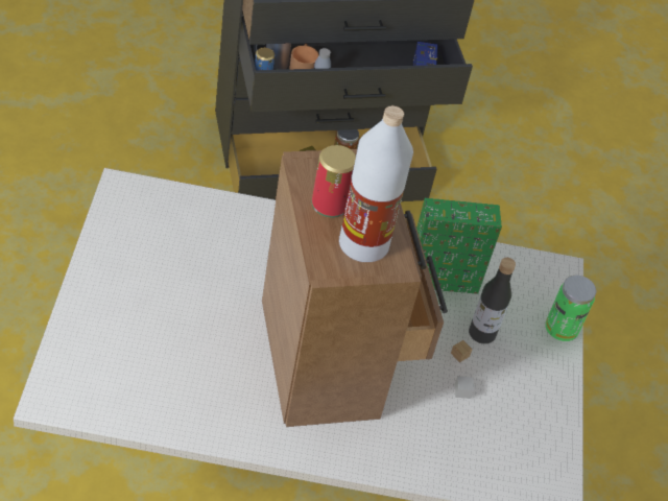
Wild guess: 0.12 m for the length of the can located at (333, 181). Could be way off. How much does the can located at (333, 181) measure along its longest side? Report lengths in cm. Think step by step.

Depth ≈ 214.6 cm
Endpoints: (325, 216), (340, 145)
Size in the image = √((340 - 325)² + (216 - 145)²) = 73 px
Focal length ≈ 1240 px
Actual size = depth · size in the image / focal length = 214.6 · 73 / 1240 = 12.6 cm
